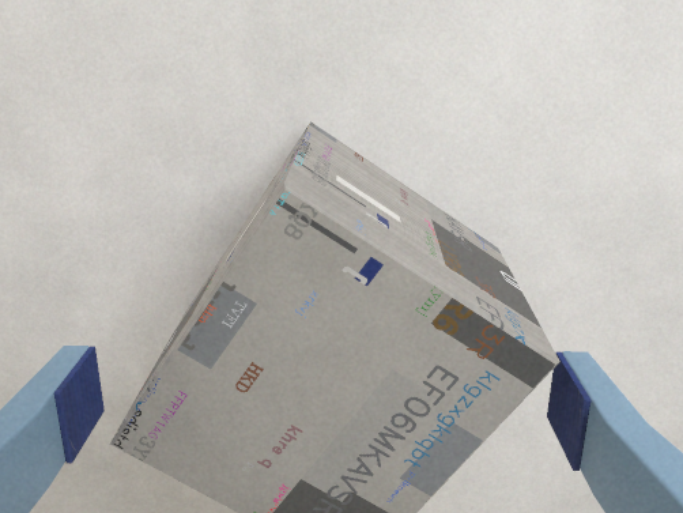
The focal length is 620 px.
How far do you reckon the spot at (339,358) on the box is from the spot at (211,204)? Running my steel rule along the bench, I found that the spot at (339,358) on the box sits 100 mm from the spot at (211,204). 100 mm.
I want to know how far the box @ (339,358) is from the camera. Approximately 168 mm.
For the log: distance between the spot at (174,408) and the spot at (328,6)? Approximately 140 mm.
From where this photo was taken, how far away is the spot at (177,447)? Approximately 181 mm.
